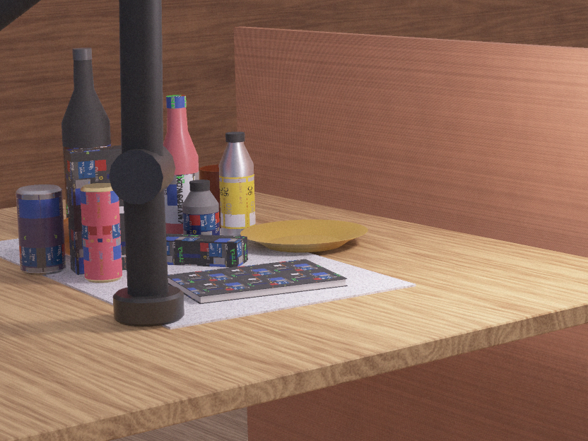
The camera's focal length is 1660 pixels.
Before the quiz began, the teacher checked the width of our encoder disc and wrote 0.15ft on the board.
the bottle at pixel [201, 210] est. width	0.2ft
